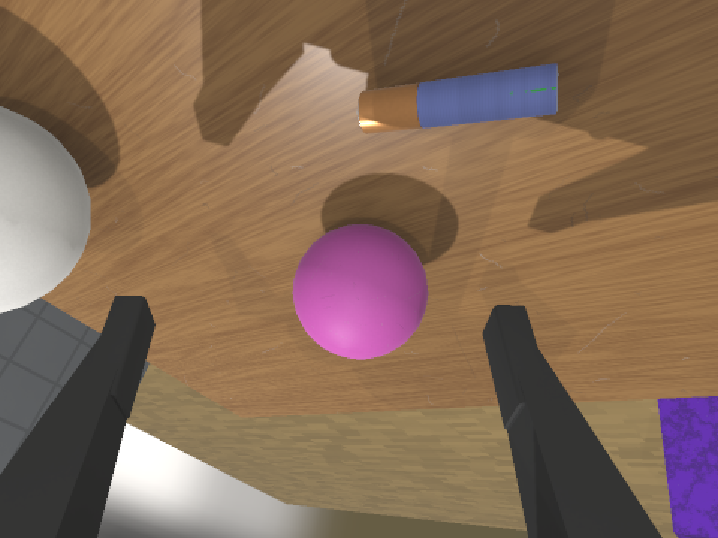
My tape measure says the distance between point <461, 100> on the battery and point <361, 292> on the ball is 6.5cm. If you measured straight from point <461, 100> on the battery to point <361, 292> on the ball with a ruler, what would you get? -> 6.5cm
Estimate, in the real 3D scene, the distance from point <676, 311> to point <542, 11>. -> Around 13.3cm
